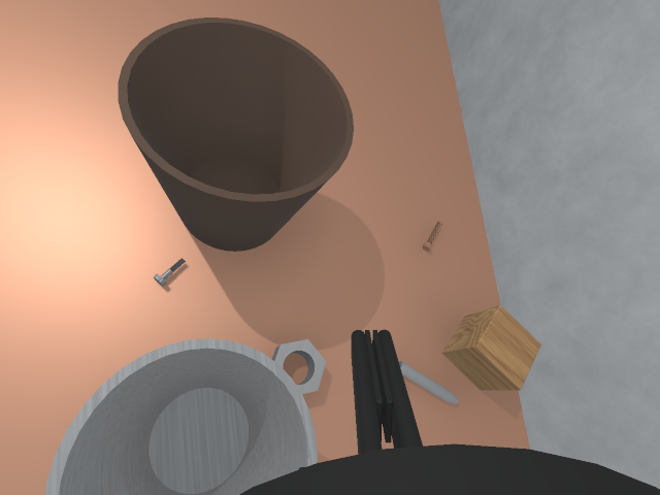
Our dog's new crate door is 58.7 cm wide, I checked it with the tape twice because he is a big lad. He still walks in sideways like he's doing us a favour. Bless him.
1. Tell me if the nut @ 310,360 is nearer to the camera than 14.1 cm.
no
